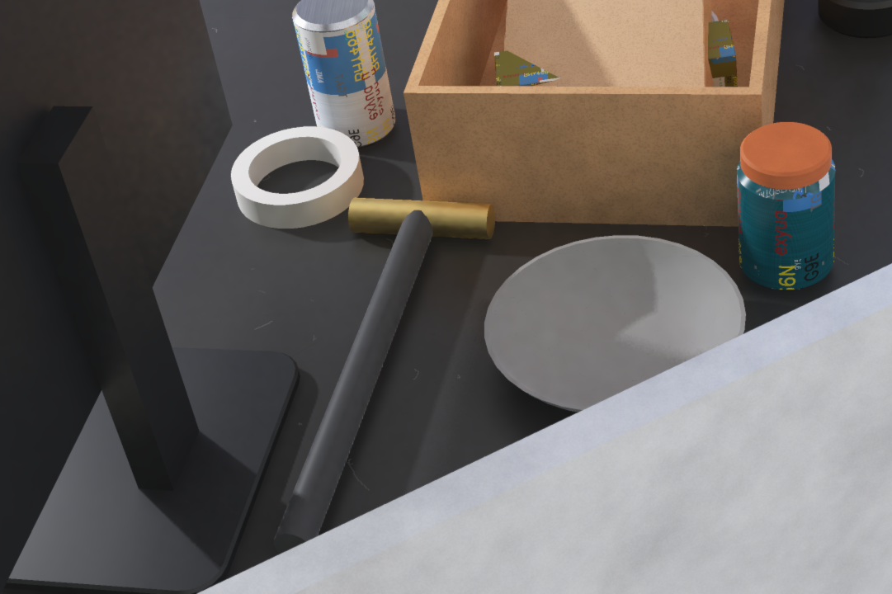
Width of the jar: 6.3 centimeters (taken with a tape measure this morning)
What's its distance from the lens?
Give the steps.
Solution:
Physical size: about 6.3 cm, as given
Opposite edges: (738, 206), (834, 206)
Size in pixels = 834 - 738 = 96 px
Focal length: about 1670 px
Depth = focal length * physical size / size in pixels = 1670 * 6.3 / 96 = 109.6 cm
